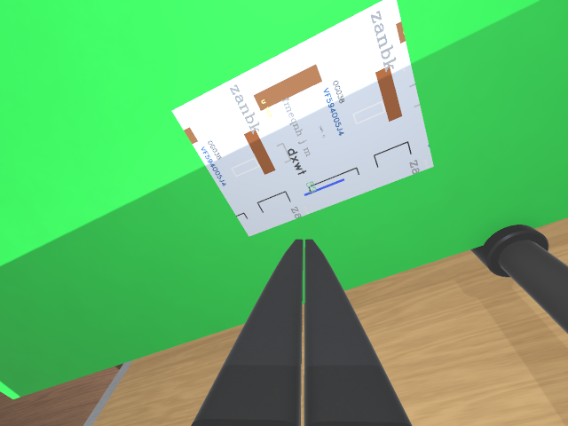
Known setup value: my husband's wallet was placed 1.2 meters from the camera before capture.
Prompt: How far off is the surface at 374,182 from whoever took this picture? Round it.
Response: 0.37 meters or so.

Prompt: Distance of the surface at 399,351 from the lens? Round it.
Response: About 0.57 meters from the camera.

